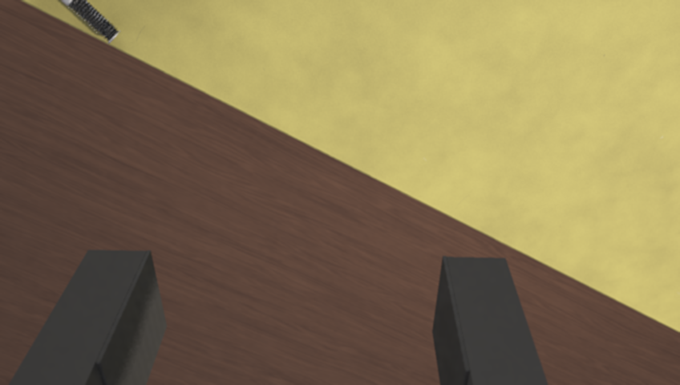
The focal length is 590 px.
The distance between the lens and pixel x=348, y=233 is 128cm.
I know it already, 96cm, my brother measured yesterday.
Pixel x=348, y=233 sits 96cm from the camera.
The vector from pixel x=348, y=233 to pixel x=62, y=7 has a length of 71cm.
